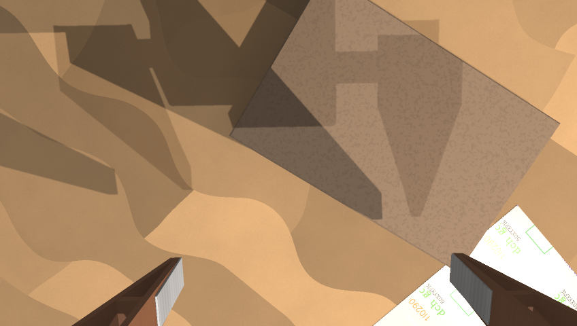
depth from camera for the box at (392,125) Somewhere near 15.7 cm.
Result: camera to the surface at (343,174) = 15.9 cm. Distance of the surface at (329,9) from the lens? Depth: 15.1 cm.
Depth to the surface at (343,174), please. Based on your figure, 15.9 cm.
